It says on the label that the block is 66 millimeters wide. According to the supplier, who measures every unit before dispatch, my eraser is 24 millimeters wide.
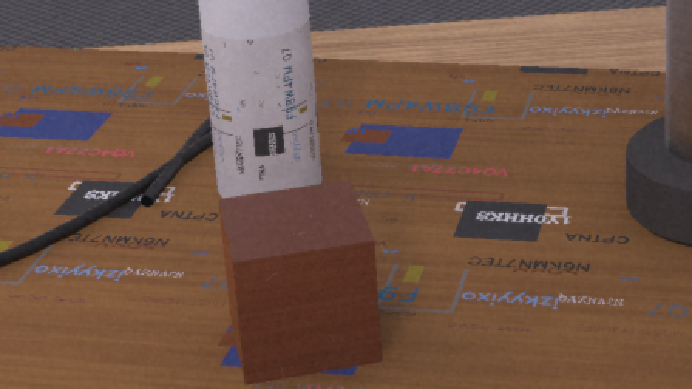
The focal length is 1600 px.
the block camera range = 700 millimeters.
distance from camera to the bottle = 837 millimeters.
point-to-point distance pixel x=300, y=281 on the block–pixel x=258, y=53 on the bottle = 172 millimeters.
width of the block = 66 millimeters.
